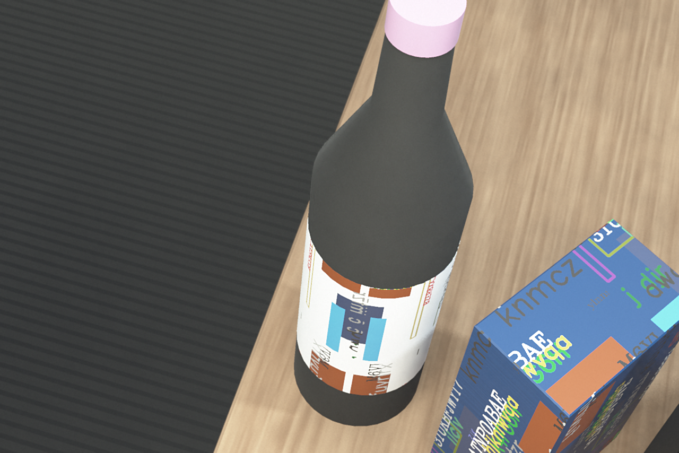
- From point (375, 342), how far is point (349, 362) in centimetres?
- Approx. 2.8 cm
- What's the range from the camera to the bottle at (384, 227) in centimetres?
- Approx. 50.7 cm
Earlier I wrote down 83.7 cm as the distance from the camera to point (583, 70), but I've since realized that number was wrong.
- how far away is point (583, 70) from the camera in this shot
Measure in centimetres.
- Approx. 84.4 cm
